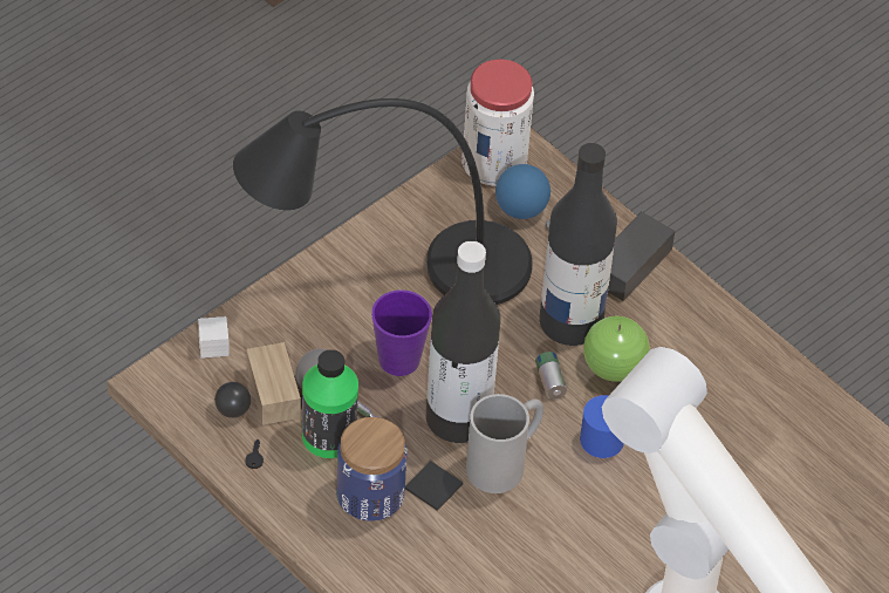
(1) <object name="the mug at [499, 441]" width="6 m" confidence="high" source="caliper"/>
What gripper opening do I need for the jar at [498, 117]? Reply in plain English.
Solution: It's about 8 centimeters across.
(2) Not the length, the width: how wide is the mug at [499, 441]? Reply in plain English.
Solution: 6 m can't be right. It looks like about 6 centimeters.
